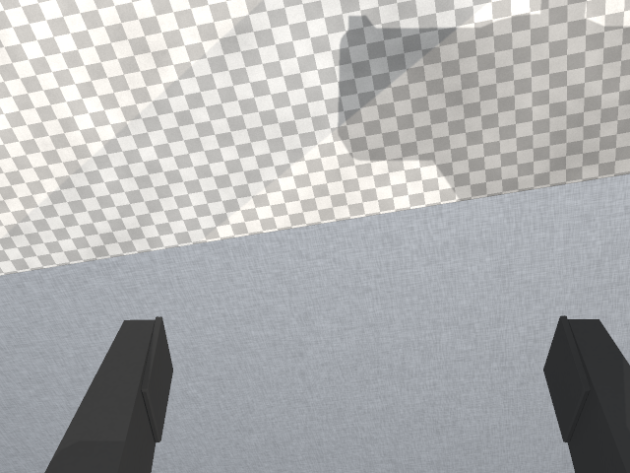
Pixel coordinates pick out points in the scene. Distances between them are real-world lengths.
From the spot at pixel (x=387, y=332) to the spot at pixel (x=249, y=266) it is 35.8 cm.
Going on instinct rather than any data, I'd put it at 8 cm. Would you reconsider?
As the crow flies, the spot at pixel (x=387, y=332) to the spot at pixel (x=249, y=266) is 35.8 cm.
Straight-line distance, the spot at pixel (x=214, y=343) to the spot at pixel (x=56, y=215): 123.8 cm.
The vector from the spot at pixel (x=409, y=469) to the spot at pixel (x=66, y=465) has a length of 203.2 cm.
